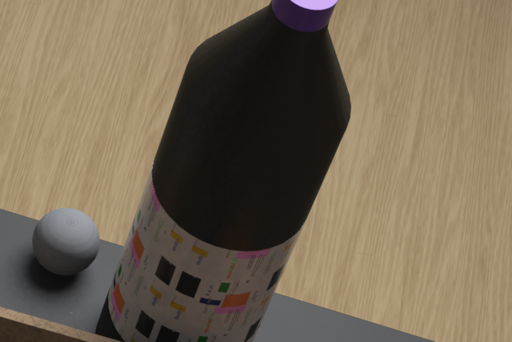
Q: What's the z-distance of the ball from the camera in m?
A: 1.3 meters
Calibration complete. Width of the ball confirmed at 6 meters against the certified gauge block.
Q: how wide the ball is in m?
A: I think there's been a mix-up: it looks like 0.04 meters, not 6 meters.
